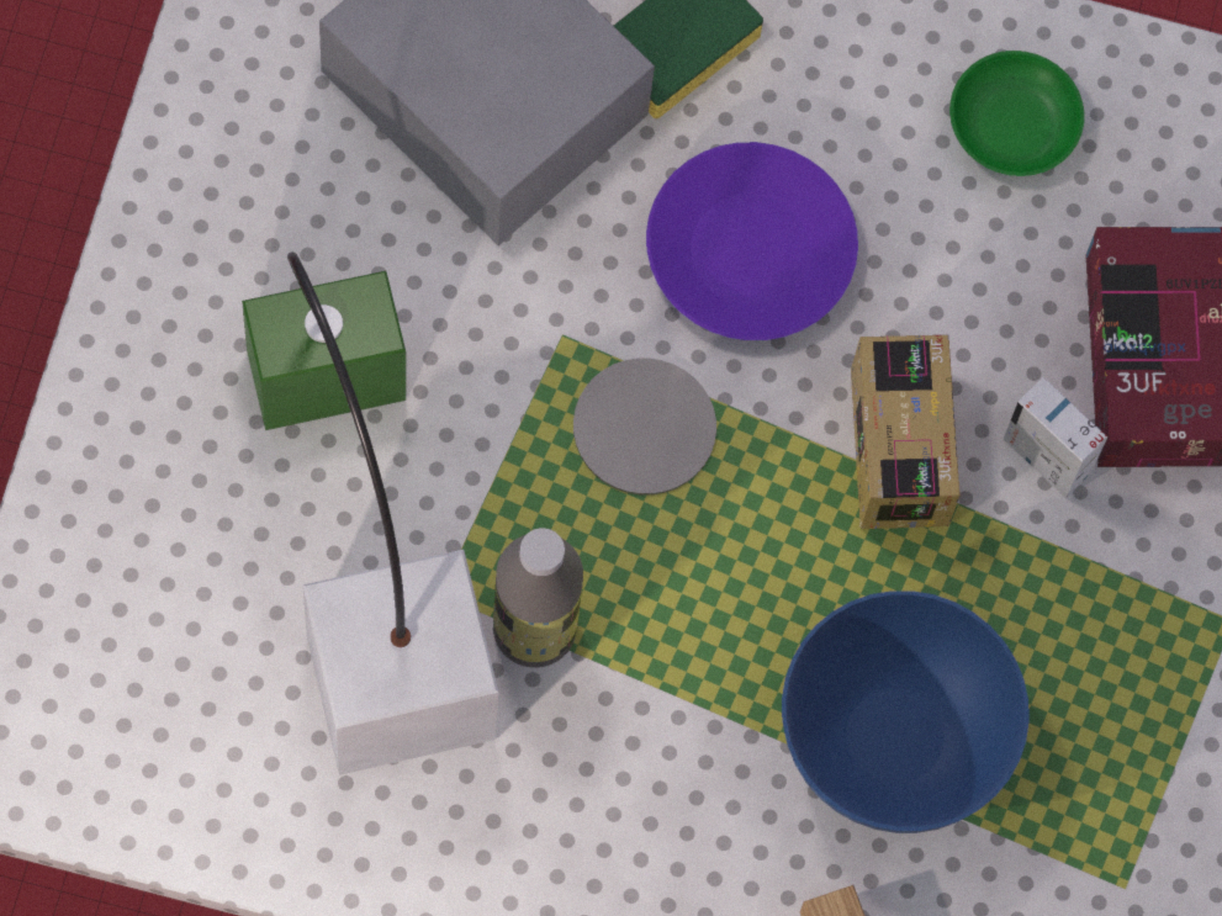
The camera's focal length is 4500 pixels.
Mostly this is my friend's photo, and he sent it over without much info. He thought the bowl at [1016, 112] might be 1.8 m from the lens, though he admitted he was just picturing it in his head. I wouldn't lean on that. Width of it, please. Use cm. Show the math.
Depth ~ 337.3 cm
Edges: (950, 113), (1084, 113)
Size in the image = 1084 - 950 = 134 px
True size = depth * size in the image / focal length = 337.3 * 134 / 4500 = 10.0 cm
